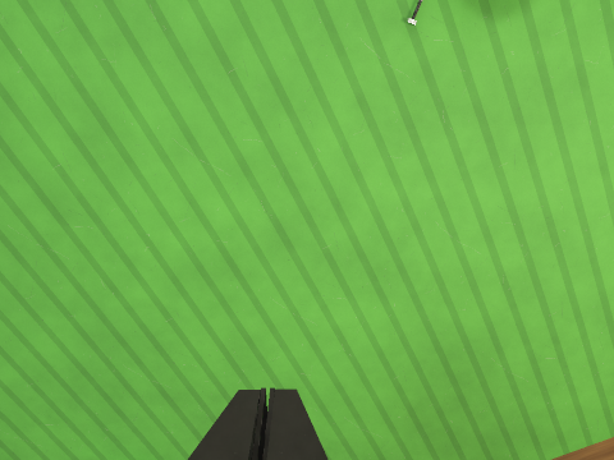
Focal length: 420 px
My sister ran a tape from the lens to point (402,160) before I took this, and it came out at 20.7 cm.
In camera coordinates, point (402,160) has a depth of 20.7 cm.
